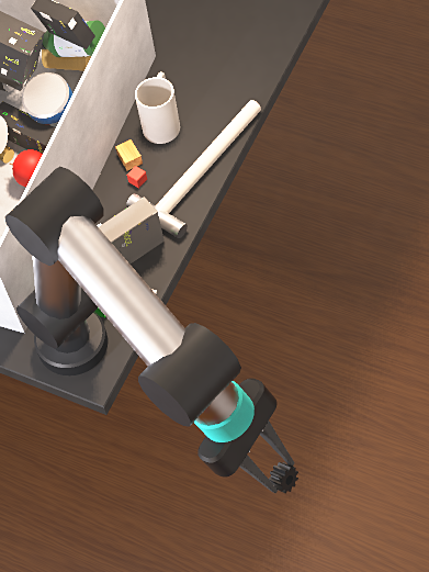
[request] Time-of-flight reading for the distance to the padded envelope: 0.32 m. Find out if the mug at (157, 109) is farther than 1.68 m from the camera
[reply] Yes.
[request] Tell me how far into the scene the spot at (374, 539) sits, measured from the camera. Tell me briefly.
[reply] Close to 2.84 m.
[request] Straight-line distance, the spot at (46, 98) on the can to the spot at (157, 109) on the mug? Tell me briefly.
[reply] ~0.2 m
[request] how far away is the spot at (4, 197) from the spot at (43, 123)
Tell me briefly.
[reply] Roughly 0.14 m in a straight line.
